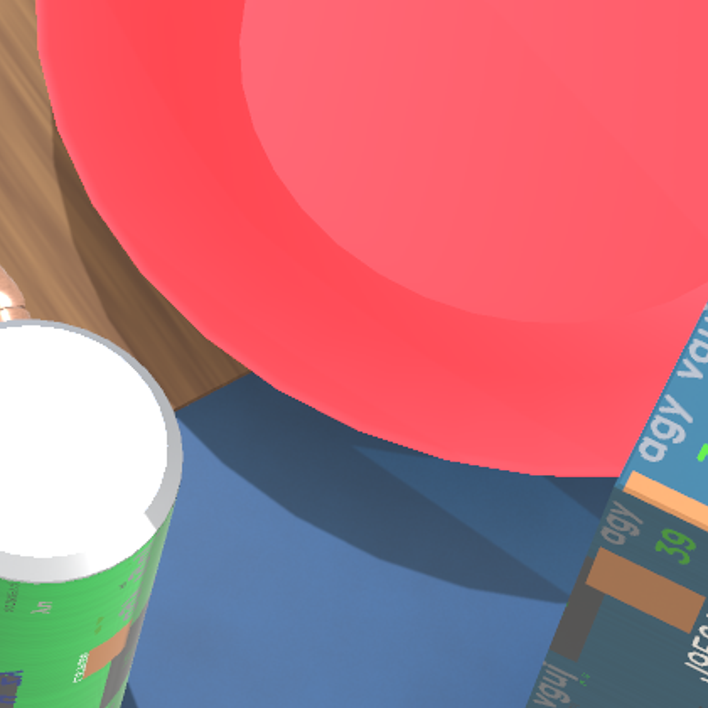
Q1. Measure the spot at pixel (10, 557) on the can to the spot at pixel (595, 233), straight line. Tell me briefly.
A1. Close to 0.25 m.

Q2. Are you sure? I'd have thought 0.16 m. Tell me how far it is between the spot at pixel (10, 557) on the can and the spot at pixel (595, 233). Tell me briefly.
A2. Around 0.25 m, point to point.

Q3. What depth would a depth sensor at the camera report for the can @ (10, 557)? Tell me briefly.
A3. It's roughly 1.32 m from the lens.

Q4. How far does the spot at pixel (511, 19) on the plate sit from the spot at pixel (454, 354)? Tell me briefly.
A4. It's about 0.1 m.

